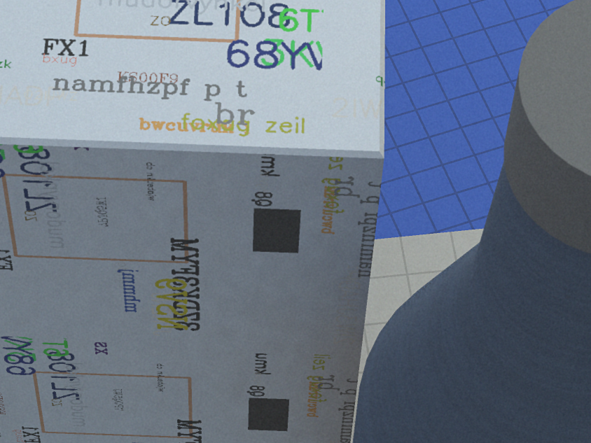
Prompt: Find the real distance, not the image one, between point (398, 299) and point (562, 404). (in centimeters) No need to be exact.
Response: Around 21cm

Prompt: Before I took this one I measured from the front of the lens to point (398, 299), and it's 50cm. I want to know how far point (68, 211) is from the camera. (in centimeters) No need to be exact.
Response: Around 34cm

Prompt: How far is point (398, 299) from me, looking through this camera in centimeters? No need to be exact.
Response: 50cm

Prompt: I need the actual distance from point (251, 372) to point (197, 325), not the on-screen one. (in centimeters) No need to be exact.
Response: Around 2cm

